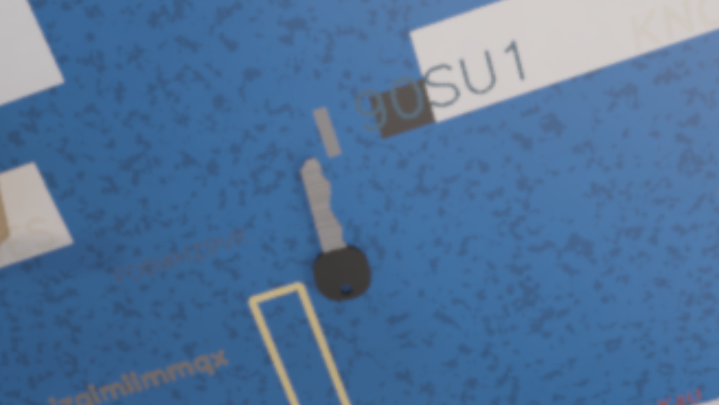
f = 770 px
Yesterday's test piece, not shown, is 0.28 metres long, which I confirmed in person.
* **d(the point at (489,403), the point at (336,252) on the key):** 0.087 metres
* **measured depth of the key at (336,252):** 0.263 metres
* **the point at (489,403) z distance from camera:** 0.291 metres
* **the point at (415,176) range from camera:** 0.26 metres
